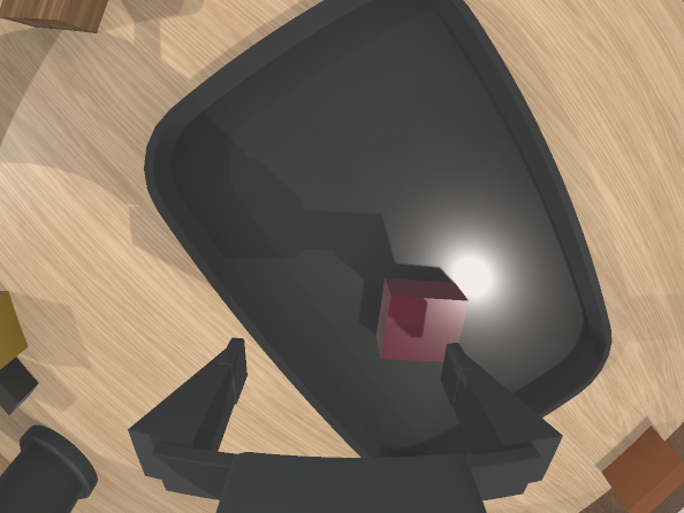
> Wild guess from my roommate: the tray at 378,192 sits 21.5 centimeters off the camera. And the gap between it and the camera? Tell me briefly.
19 centimeters, roughly.
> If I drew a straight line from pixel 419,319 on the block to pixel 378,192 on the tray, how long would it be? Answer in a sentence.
My estimate is 6.8 centimeters.
